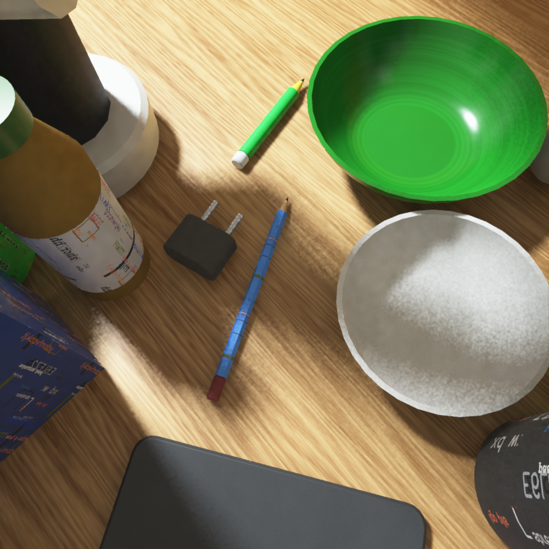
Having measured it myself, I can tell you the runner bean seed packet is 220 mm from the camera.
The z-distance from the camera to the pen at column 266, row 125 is 321 mm.
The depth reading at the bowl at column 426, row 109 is 330 mm.
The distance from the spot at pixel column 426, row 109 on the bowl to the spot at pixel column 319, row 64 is 88 mm.
